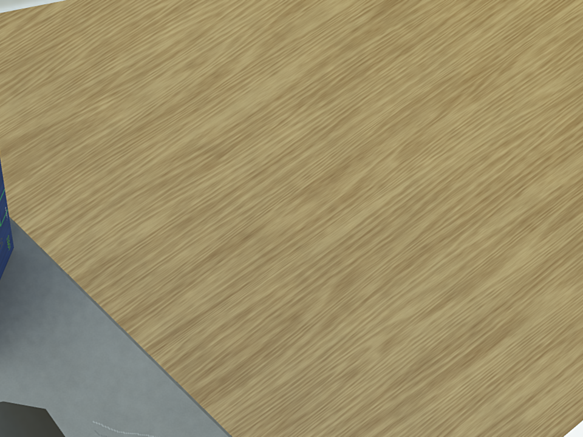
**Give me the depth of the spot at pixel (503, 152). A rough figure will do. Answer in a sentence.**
Seen from the camera, the spot at pixel (503, 152) lies at a depth of 2.1 m.

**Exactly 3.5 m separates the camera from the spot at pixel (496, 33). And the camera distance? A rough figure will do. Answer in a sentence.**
The depth of the spot at pixel (496, 33) is 3.5 m.

